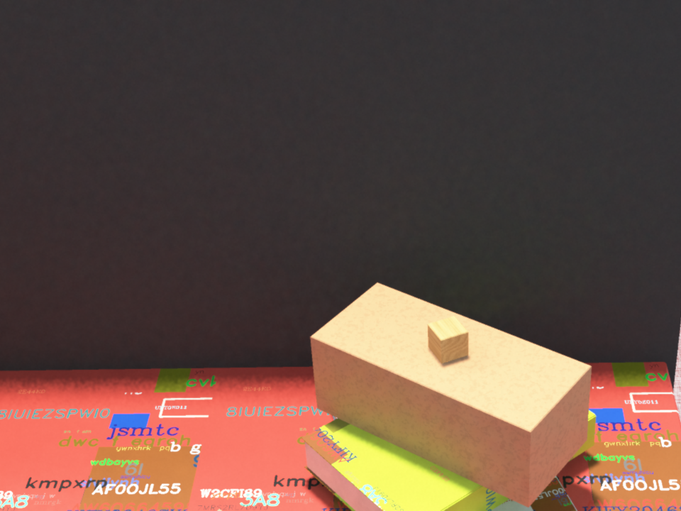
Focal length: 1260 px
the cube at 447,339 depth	103.8 centimetres
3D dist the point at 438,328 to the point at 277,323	24.1 centimetres
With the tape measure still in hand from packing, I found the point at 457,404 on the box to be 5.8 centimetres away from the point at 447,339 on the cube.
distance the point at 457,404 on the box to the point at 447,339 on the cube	5.8 centimetres
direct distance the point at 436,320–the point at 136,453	31.8 centimetres
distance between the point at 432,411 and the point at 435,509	8.1 centimetres
